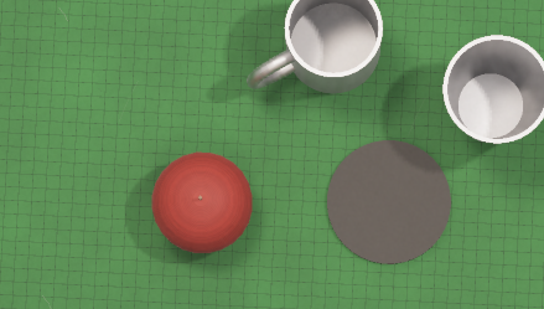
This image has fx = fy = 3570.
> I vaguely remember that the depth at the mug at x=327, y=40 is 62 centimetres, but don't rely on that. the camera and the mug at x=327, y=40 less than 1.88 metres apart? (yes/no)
no
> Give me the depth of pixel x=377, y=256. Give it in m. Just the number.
2.64
